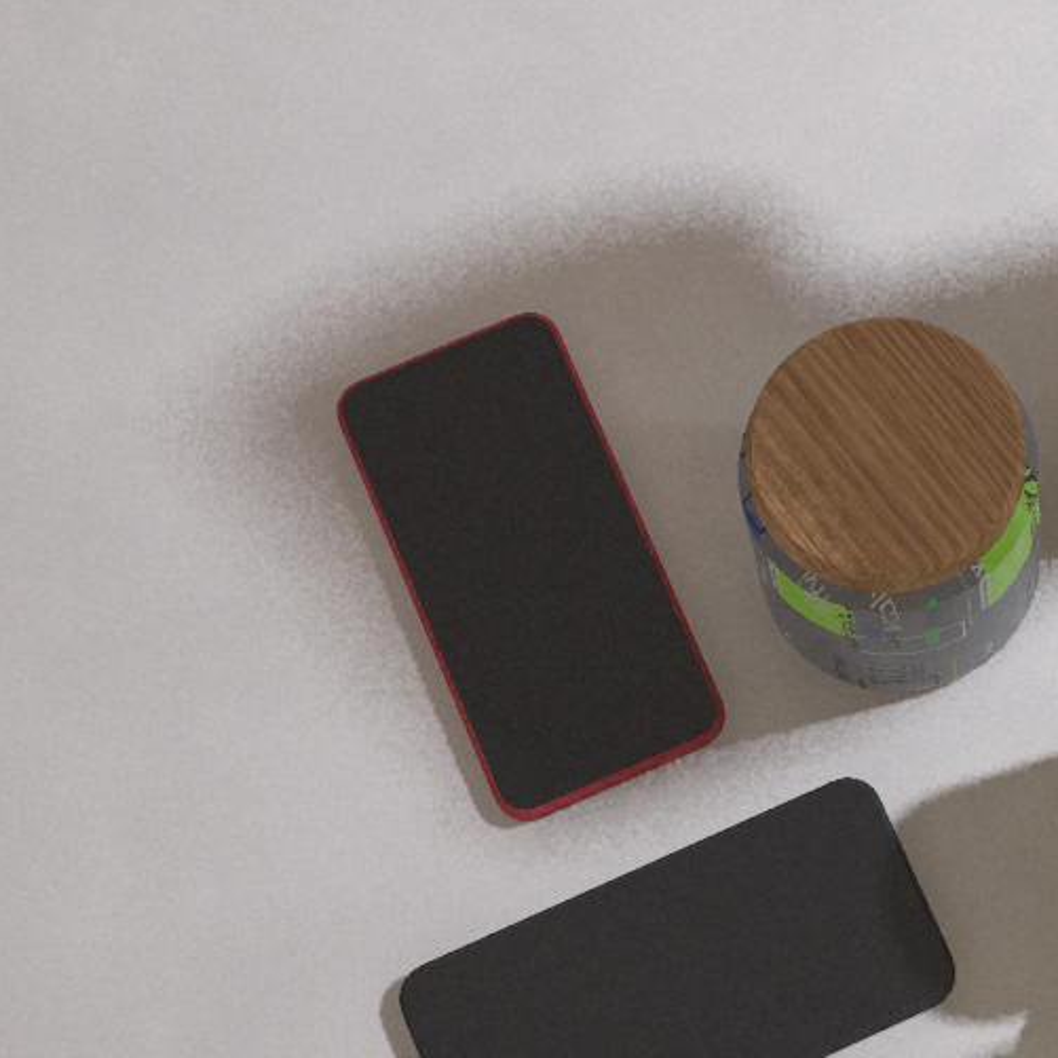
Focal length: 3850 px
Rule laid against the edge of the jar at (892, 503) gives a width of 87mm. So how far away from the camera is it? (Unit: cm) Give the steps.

Real span = 8.7 cm (your figure)
Opposite edges: (744, 508), (1038, 501)
Span in the image = sqrt((1038 - 744)**2 + (508 - 501)**2) = 294 px
Distance from the camera = focal length * real span / span in the image = 3850 * 8.7 / 294 = 113.9 cm
